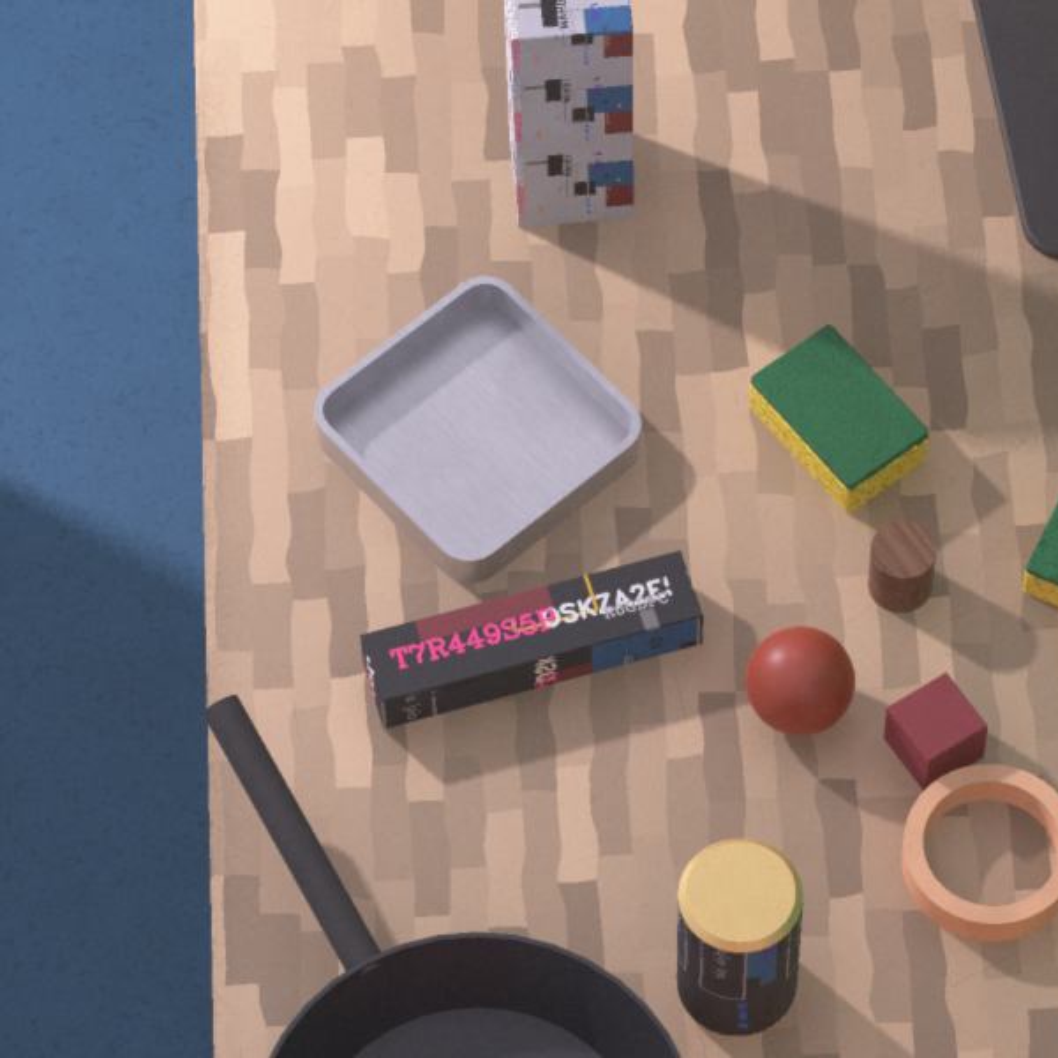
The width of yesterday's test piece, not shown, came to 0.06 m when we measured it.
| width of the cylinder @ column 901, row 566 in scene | 0.04 m. |
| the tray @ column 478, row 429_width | 0.15 m. |
